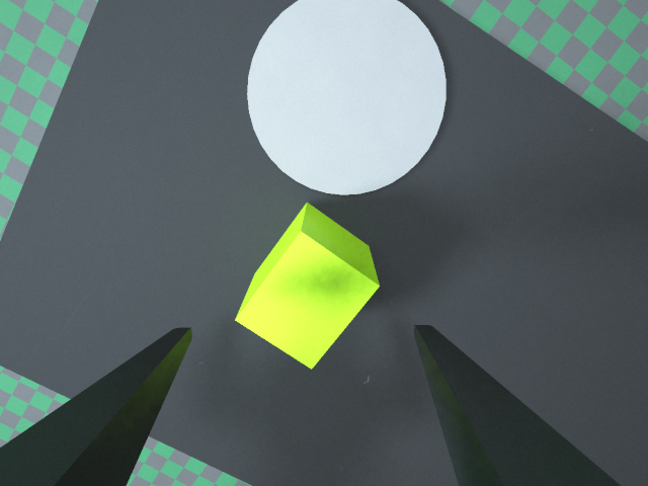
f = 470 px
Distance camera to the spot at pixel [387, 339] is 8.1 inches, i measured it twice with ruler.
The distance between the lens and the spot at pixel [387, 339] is 8.1 inches.
